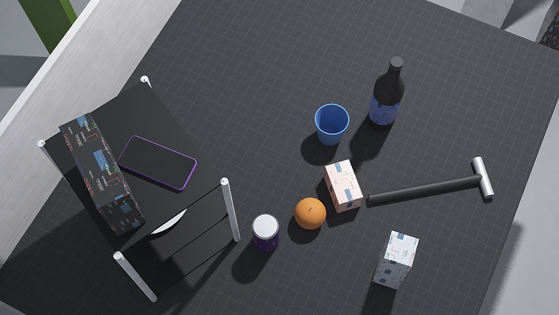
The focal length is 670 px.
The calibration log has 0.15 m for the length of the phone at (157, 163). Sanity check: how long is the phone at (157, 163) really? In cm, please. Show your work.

Physical span ~ 15.0 cm, as given
No estimate is needed, so the answer is 15.0 cm.
